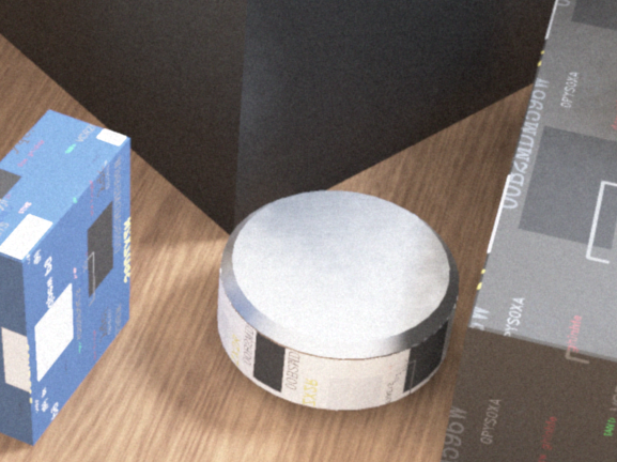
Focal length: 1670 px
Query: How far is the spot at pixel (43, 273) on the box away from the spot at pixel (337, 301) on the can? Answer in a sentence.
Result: Between the spot at pixel (43, 273) on the box and the spot at pixel (337, 301) on the can, the distance is 108 mm.
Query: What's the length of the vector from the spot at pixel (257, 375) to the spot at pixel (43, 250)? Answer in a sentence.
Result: The 3D distance between the spot at pixel (257, 375) and the spot at pixel (43, 250) comes to 102 mm.
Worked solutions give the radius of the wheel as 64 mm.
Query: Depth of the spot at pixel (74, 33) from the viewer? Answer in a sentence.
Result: Measured from the camera, the spot at pixel (74, 33) is 676 mm away.
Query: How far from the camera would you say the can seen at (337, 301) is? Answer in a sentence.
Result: The distance from the camera to the can seen at (337, 301) is 574 mm.
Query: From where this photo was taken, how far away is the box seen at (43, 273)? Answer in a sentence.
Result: In camera coordinates, the box seen at (43, 273) has a depth of 520 mm.
